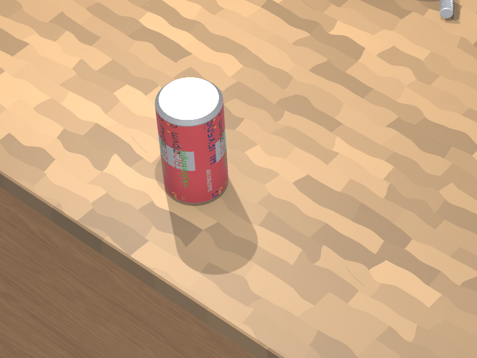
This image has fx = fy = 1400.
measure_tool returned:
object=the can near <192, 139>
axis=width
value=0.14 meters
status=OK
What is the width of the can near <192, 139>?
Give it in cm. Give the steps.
Real size = 14.0 cm (from the question)
No estimate is needed, so the answer is 14.0 cm.
